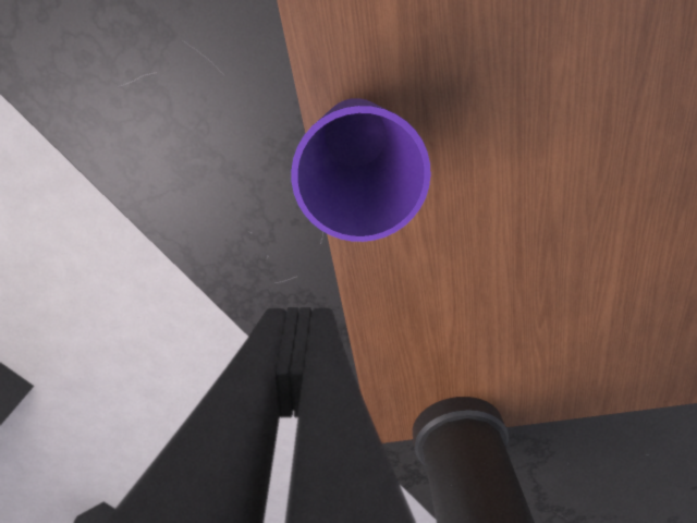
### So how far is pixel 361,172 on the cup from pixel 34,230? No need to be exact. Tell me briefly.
Estimated: 141 centimetres.

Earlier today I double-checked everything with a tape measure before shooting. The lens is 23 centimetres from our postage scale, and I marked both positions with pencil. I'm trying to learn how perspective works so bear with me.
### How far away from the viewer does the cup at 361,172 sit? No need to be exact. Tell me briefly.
Depth: 29 centimetres.

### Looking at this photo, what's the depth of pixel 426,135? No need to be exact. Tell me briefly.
I'd estimate 30 centimetres.

